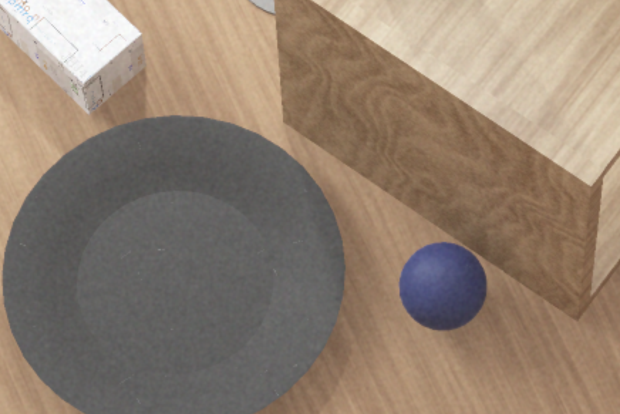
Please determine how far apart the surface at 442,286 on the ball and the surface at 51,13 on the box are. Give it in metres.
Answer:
about 0.38 meters
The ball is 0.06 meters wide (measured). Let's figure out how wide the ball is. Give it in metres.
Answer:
0.06 meters
